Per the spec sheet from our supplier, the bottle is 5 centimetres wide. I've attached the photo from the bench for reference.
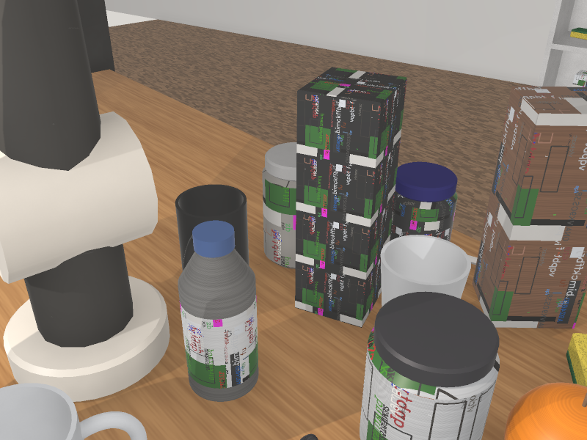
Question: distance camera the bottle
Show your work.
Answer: Real span = 5.0 cm (from the question)
Edges: (181, 315), (256, 307)
Span in the image = √((256 − 181)² + (315 − 307)²) = 75 px
Focal length ≈ 590 px
Depth = focal length × real span ÷ span in the image = 590 × 5.0 ÷ 75 = 39.3 cm
